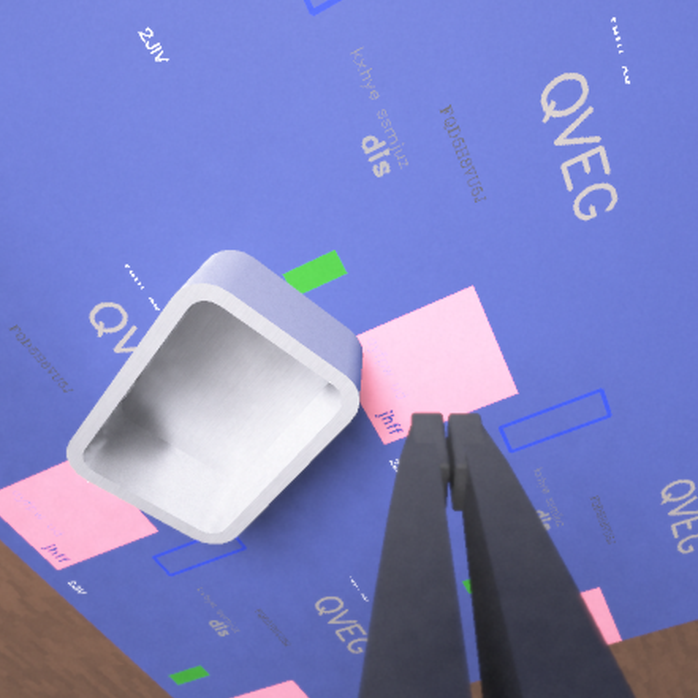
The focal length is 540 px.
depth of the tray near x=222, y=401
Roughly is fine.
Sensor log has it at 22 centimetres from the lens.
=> 22 centimetres
